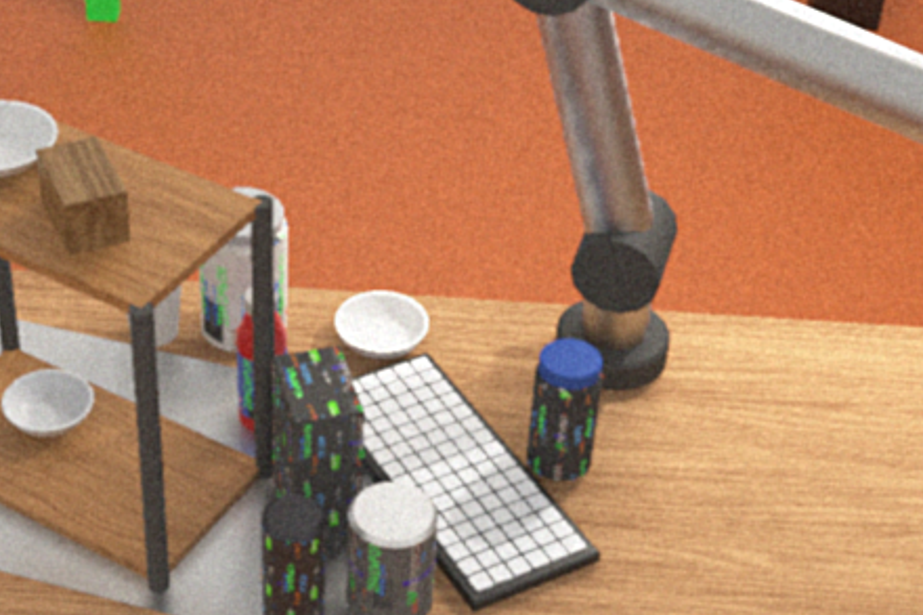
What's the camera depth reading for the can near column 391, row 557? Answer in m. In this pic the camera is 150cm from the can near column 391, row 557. 1.5 metres
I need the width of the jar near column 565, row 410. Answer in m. 0.06 metres
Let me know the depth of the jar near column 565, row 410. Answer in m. 1.64 metres
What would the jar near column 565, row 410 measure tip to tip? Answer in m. 0.13 metres
